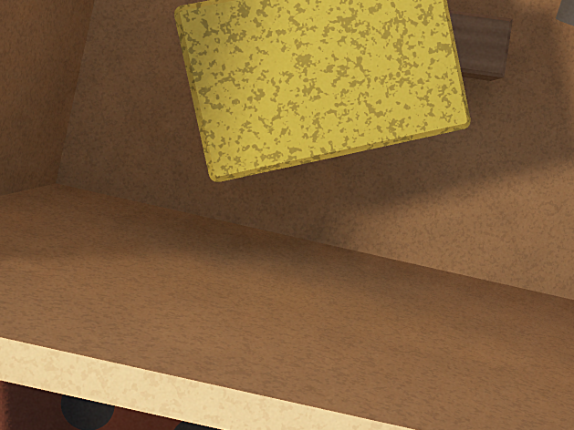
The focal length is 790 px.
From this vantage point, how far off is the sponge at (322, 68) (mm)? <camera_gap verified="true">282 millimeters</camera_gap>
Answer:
282
